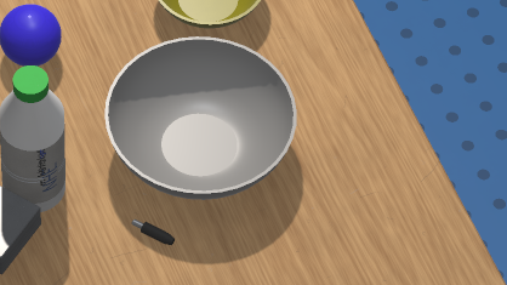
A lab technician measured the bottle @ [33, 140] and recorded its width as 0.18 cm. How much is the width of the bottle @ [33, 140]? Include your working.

0.18 cm can't be right, so I'll go by the picture.
Depth: about 272.1 cm
Edge pixels: (0, 140), (63, 137)
Size in the image = sqrt((63 - 0)^2 + (140 - 137)^2) = 63 px
Focal length: about 3170 px
Real size = depth * size in the image / focal length = 272.1 * 63 / 3170 = 5.4 cm
